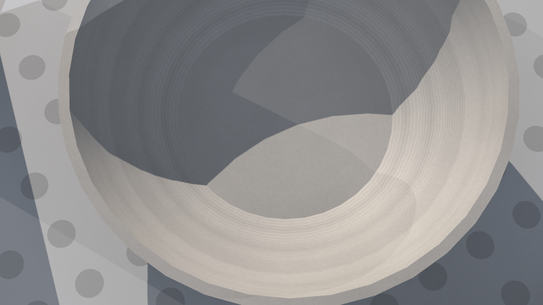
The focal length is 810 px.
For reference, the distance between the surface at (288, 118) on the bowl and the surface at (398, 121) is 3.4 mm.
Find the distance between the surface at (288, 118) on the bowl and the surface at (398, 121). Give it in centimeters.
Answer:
About 3.4 cm, going by the photo. Is 3.4 mm a typo?
